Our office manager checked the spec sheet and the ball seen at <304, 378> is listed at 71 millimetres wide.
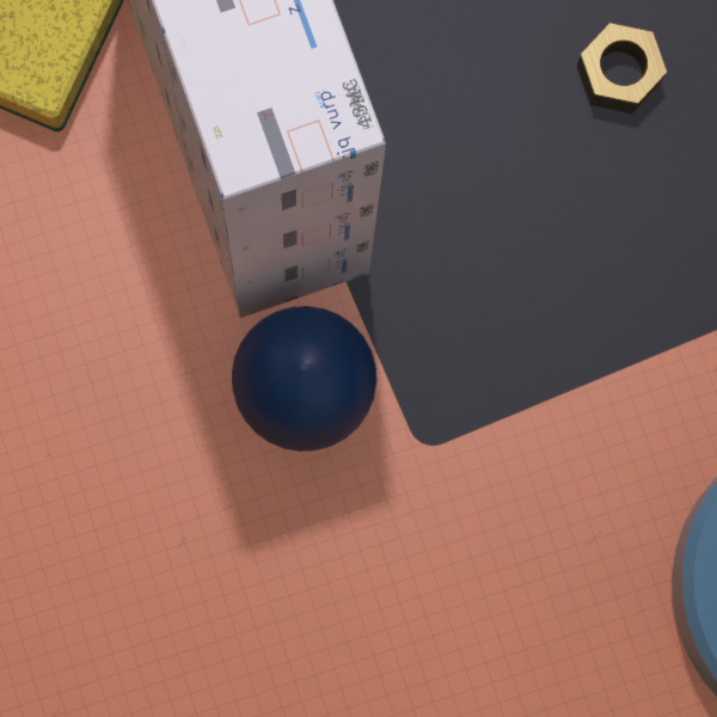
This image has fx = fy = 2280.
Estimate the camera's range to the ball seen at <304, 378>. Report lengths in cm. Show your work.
True span = 7.1 cm (as stated)
Endpoints: (232, 378), (375, 378)
Span in pixels = 375 - 232 = 143 px
Distance from the camera = focal length * true span / span in pixels = 2280 * 7.1 / 143 = 113.2 cm
